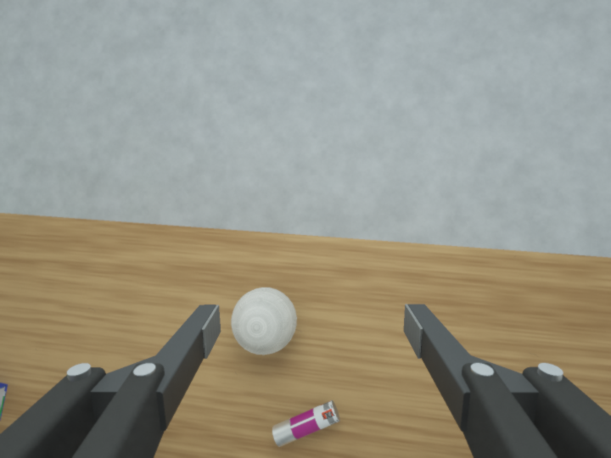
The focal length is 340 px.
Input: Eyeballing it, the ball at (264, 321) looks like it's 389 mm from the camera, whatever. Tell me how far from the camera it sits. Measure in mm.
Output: 322 mm.
